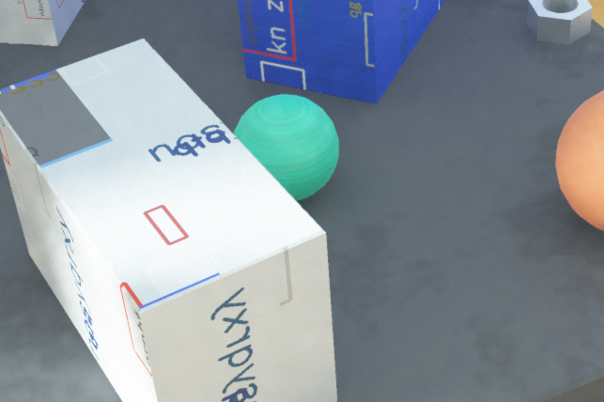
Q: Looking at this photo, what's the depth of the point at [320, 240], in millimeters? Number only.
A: 385
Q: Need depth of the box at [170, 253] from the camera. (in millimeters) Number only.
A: 380
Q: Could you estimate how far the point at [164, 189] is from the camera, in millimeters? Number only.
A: 404
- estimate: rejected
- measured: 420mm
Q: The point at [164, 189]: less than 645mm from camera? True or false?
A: True
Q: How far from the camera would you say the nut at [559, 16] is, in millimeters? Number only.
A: 608
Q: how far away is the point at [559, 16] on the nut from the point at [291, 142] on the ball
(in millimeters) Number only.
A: 174
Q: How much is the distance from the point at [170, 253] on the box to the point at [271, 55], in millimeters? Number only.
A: 217
